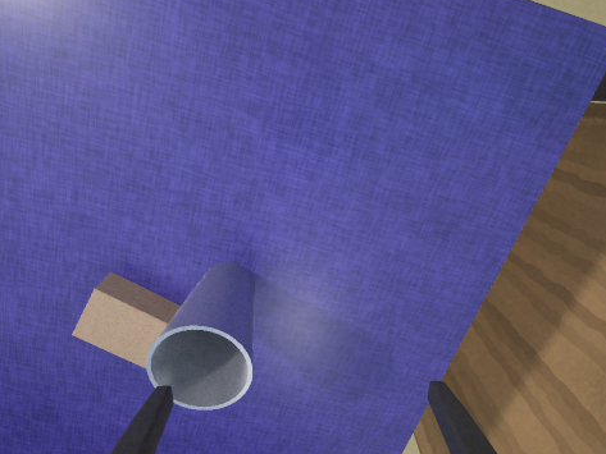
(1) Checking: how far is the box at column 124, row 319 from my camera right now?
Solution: 320 mm
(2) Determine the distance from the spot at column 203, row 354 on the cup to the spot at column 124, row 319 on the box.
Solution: 83 mm
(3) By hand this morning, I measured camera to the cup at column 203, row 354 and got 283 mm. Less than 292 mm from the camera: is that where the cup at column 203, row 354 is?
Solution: yep
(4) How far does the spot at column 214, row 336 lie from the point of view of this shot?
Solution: 302 mm
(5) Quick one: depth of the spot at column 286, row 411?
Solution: 388 mm
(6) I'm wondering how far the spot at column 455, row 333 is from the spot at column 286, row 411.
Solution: 190 mm
